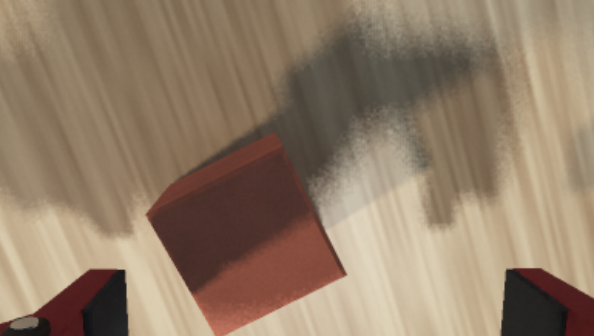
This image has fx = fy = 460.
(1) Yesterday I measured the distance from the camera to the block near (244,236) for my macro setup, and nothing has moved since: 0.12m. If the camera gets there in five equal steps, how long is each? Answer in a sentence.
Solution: That would be 0.024m.
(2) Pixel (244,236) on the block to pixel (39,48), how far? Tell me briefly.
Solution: Straight line: 0.091m.
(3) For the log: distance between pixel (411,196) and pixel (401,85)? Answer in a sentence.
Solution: I get 0.039m.
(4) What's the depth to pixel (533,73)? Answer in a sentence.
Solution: The camera is 0.161m from pixel (533,73).
